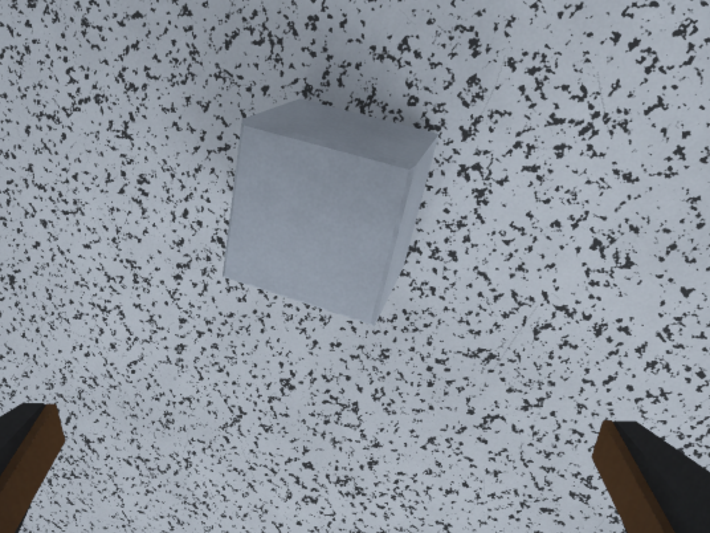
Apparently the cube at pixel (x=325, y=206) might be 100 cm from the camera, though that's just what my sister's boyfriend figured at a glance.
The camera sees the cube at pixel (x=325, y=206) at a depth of 12.7 cm.
